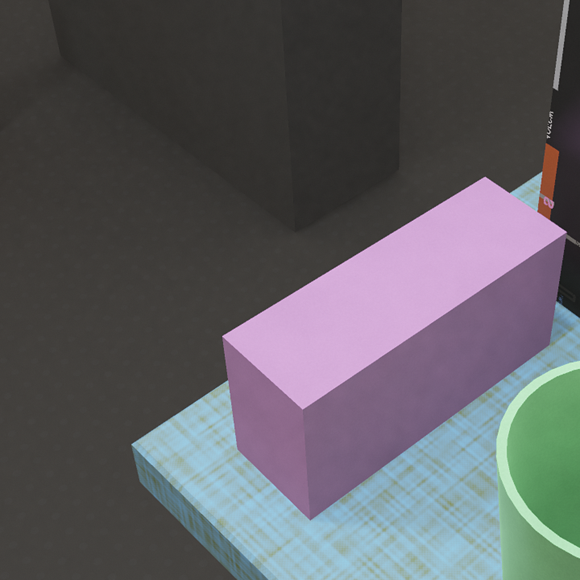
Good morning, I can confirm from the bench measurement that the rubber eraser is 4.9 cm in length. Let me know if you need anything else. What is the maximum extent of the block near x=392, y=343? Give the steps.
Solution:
Depth ≈ 48.2 cm
Endpoints: (237, 449), (549, 220)
Span in the image = sqrt((549 - 237)^2 + (449 - 220)^2) = 387 px
Focal length ≈ 1200 px
Real span = depth * span in the image / focal length = 48.2 * 387 / 1200 = 15.5 cm
